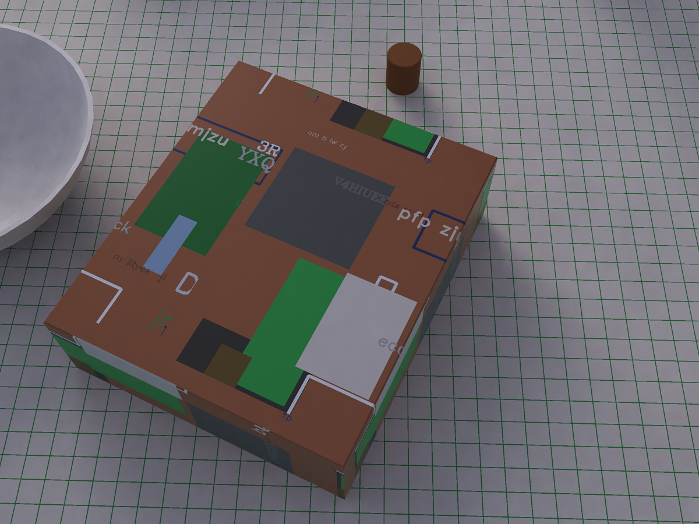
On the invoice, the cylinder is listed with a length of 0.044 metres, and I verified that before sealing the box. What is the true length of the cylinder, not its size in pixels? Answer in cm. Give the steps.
Actual size ≈ 4.4 cm (your figure)
No estimate is needed, so the answer is 4.4 cm.
